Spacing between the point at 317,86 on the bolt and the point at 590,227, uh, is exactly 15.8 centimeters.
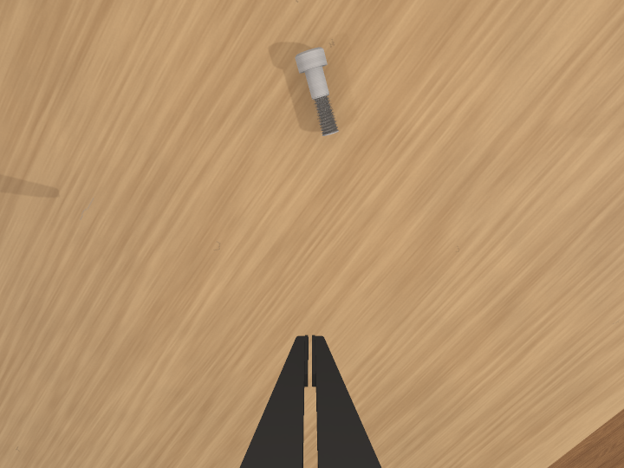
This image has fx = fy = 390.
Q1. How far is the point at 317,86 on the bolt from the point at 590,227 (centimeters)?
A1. 15.8 centimeters

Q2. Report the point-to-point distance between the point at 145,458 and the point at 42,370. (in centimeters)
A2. 9 centimeters

